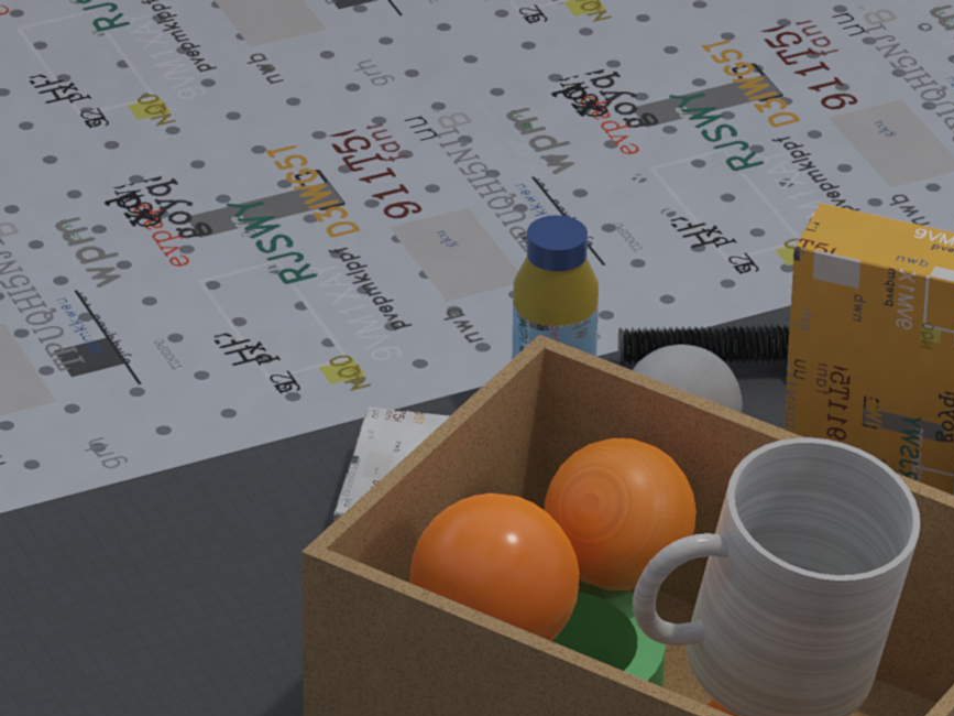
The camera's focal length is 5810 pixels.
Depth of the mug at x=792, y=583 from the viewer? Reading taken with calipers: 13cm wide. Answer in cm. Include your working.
Real size ~ 13.0 cm (from the question)
Edge pixels: (704, 689), (898, 476)
Size in the image = sqrt((898 - 704)**2 + (689 - 476)**2) = 288 px
Distance = focal length * real size / size in the image = 5810 * 13.0 / 288 = 262.3 cm
